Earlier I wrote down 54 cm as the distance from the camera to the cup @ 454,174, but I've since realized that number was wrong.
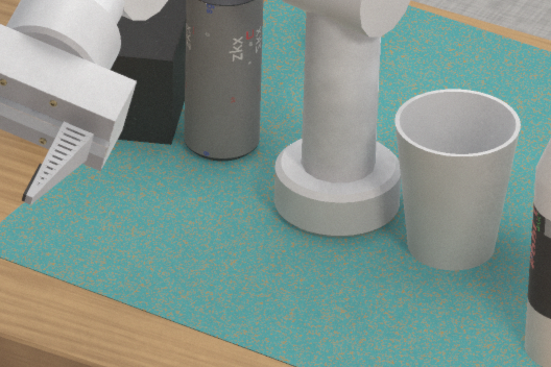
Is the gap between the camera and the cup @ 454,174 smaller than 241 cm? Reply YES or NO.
NO
